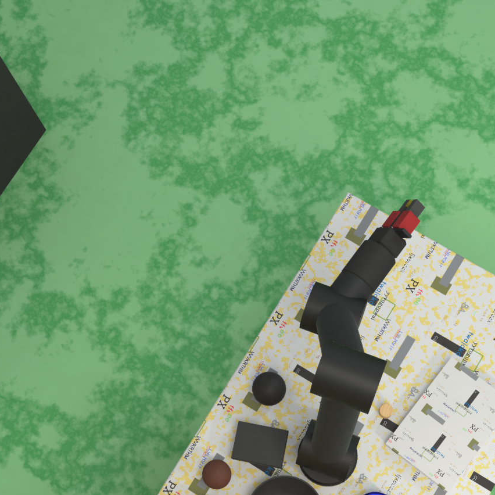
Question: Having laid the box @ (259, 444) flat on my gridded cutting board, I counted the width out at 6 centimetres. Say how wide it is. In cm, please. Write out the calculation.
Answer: Physical size ~ 6.0 cm, as given
Answer: 6.0 cm
